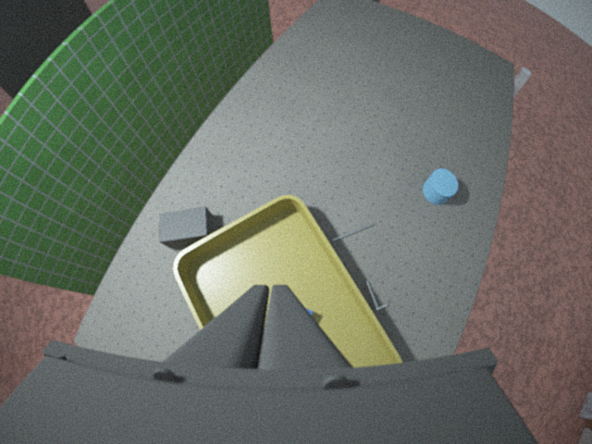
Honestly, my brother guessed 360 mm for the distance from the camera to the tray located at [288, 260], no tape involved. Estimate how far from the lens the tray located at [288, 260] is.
416 mm
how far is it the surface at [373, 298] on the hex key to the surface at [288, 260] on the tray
131 mm
